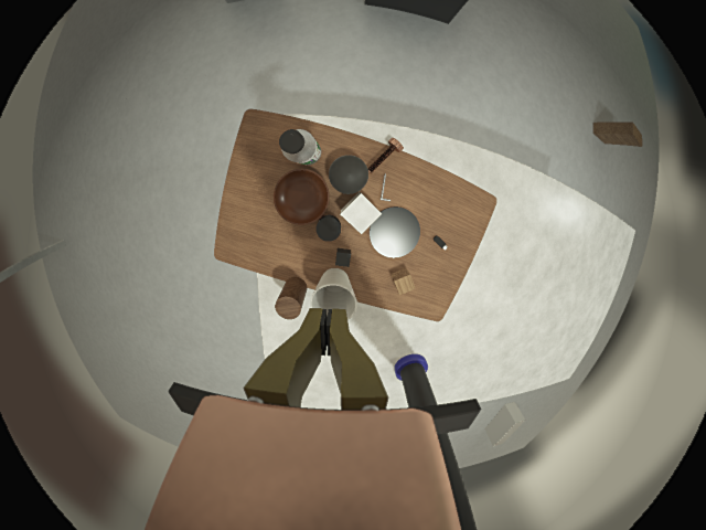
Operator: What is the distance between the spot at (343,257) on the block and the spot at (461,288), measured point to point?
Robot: Roughly 283 mm in a straight line.
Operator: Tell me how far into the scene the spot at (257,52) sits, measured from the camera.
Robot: Estimated at 947 mm.
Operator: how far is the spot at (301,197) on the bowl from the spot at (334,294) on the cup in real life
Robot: Around 203 mm.
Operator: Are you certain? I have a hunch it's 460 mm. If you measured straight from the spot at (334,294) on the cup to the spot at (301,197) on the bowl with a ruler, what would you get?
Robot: About 203 mm.
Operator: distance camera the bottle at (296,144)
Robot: That's 253 mm.
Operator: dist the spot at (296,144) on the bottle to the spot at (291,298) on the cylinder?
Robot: 252 mm
